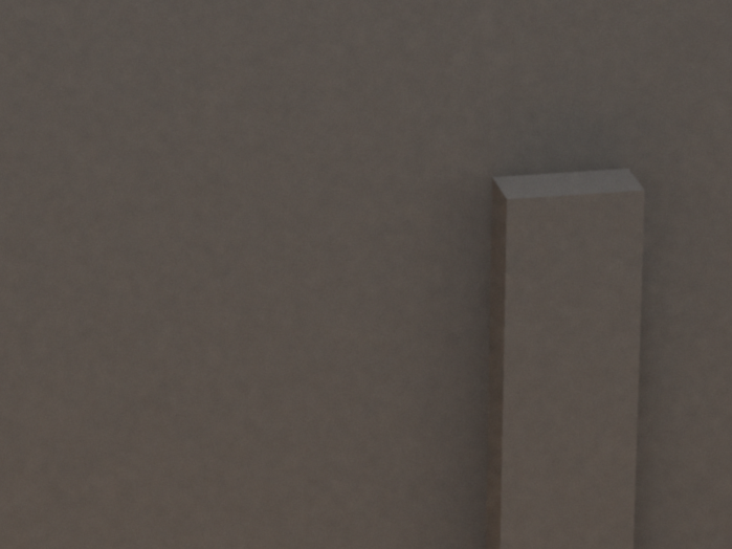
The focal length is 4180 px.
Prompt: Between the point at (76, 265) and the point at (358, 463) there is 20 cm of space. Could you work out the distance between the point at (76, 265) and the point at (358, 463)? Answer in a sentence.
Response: That's given as 20 cm.

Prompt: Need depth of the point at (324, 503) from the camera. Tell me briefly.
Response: 230 cm.

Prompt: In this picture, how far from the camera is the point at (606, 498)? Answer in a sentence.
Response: That's 230 cm.

